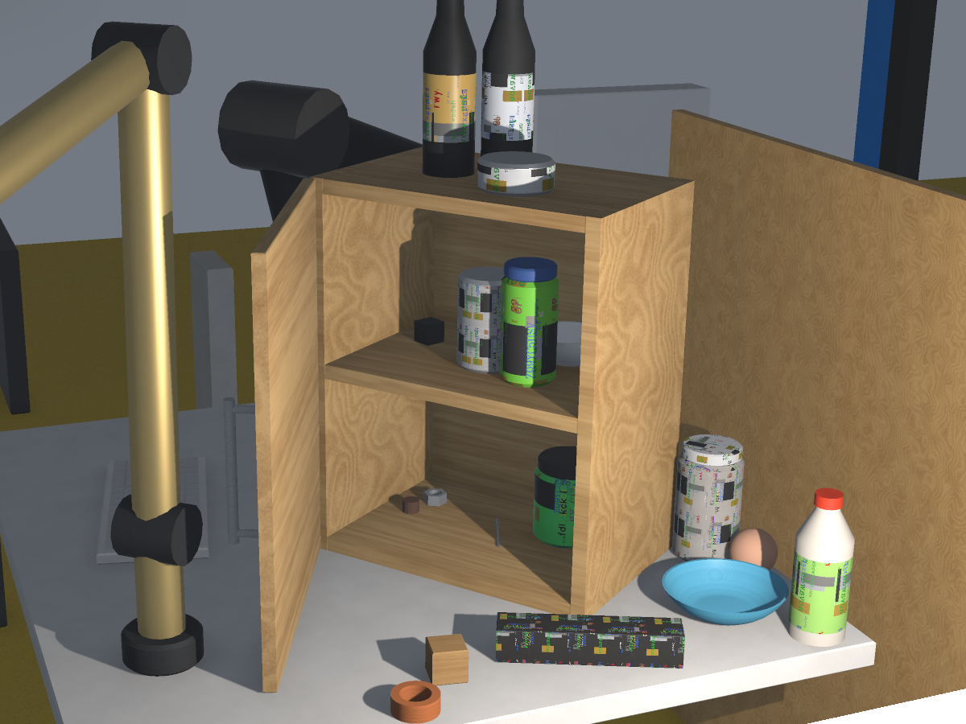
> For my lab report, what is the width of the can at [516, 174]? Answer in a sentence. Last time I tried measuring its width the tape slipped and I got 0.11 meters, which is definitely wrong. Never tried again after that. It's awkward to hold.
Measured across, the can at [516, 174] comes to 0.08 meters.
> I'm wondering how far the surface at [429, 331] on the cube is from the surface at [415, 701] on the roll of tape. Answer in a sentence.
The Euclidean distance from the surface at [415, 701] on the roll of tape to the surface at [429, 331] on the cube measures 0.52 meters.
